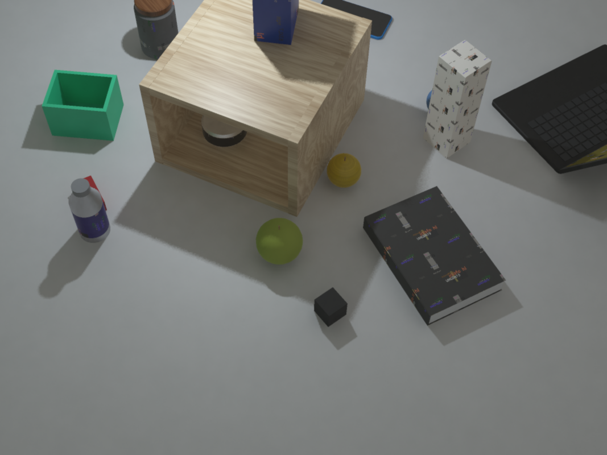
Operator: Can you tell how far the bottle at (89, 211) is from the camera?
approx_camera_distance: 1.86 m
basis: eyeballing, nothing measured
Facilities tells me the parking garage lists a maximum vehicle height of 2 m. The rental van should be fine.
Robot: 1.49 m
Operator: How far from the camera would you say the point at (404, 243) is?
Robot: 1.53 m
